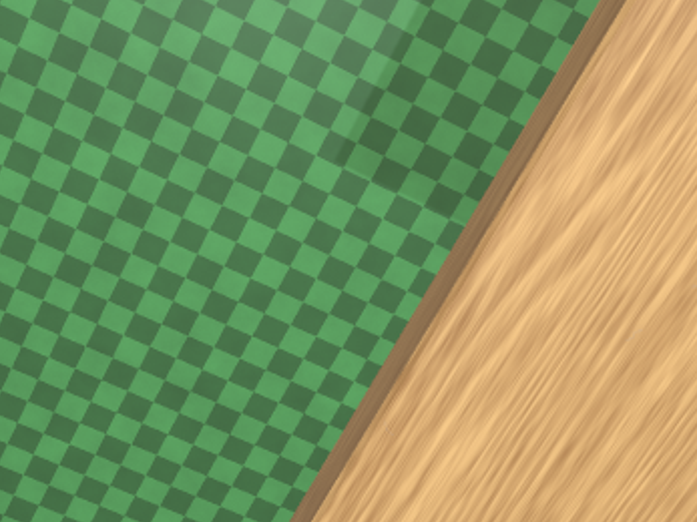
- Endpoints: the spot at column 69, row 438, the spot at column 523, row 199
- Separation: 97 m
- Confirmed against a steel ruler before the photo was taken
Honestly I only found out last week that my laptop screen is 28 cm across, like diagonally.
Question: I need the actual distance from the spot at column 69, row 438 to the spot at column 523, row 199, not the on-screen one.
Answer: I think there's been a mix-up: it looks like 96.9 cm, not 97 m.

